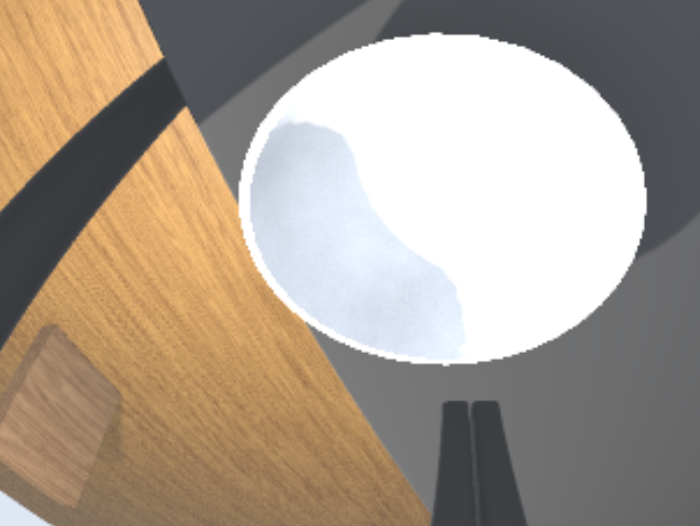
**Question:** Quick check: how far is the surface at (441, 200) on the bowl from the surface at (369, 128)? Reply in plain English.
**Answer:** Around 33 millimeters.

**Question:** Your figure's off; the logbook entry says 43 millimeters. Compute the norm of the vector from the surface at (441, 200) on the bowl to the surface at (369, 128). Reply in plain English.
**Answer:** The answer is 43 millimeters.

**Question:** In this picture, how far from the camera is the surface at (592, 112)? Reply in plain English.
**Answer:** It's 149 millimeters away.

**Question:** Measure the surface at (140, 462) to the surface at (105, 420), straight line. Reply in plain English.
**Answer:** It comes to 879 millimeters.

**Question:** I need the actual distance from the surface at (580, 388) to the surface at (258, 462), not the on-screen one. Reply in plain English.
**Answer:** Straight line: 2522 millimeters.

